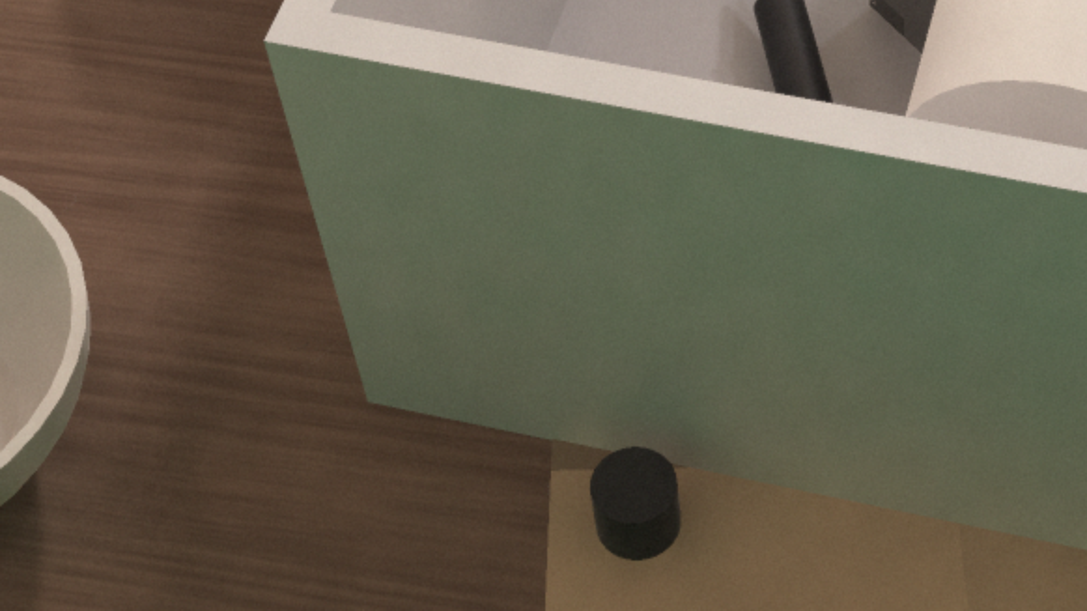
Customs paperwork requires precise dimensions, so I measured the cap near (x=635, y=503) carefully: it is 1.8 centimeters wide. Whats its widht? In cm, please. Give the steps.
Physical size = 1.8 cm, as given
So the width is 1.8 cm.
